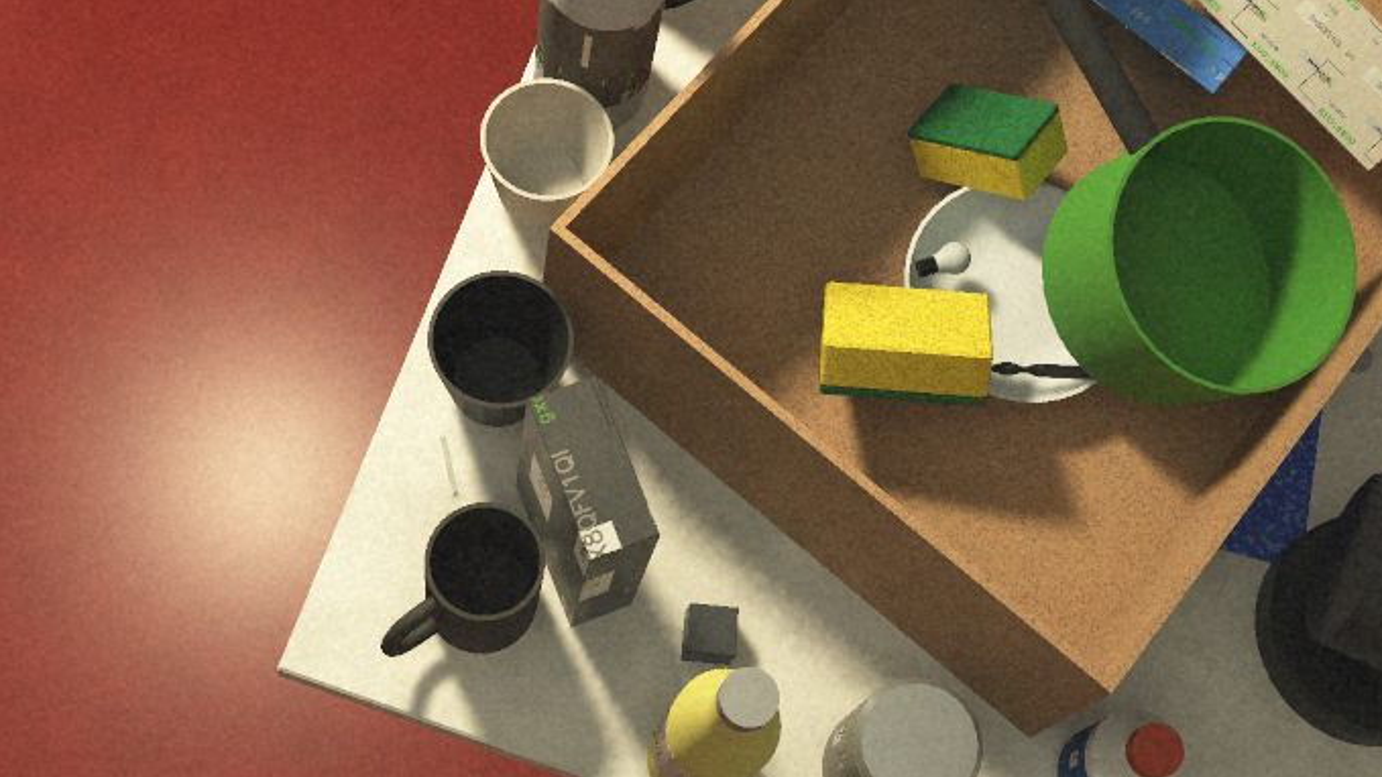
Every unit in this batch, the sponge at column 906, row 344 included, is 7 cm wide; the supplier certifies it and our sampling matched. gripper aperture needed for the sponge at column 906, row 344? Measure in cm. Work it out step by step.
Real size ≈ 7.0 cm (from the question)
So the width is 7.0 cm.
